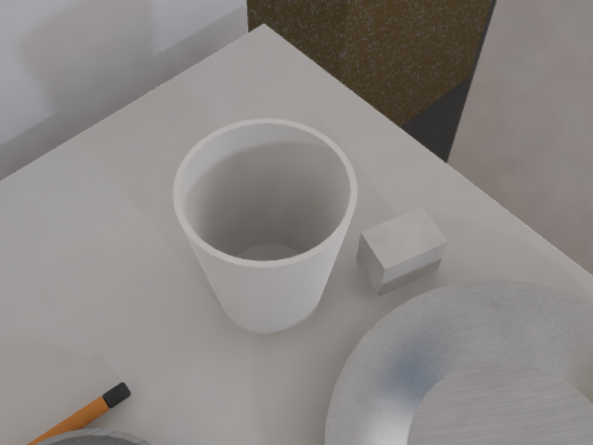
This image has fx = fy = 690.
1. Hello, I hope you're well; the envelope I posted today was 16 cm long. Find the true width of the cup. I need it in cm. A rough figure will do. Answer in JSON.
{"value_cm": 8}
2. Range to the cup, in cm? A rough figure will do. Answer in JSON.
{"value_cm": 38}
